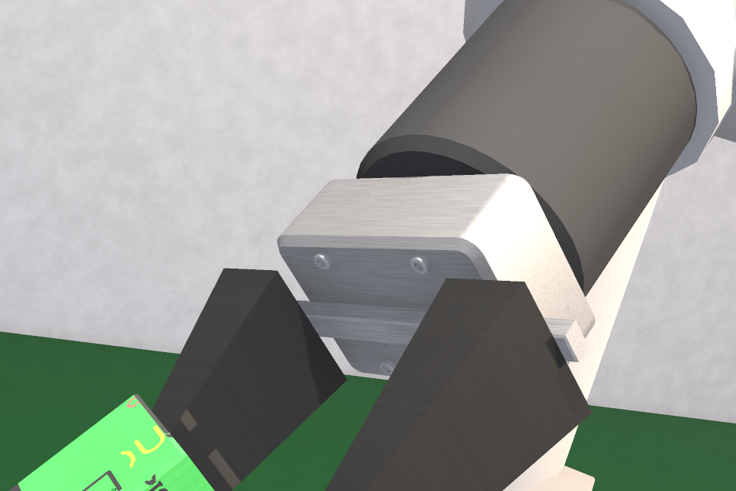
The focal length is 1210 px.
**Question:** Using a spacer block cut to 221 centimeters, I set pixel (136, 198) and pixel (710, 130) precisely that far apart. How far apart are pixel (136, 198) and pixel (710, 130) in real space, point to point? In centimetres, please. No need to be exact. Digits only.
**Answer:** 221

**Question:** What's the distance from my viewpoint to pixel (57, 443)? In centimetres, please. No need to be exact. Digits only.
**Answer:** 206

